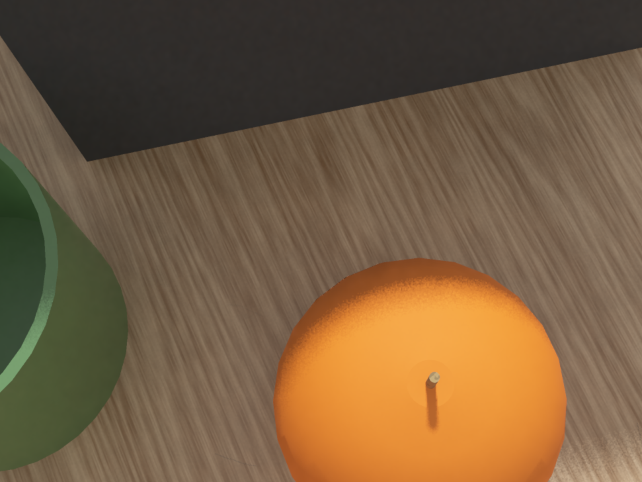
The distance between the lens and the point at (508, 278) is 317mm.
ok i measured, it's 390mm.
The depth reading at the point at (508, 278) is 390mm.
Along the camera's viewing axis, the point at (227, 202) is 401mm out.
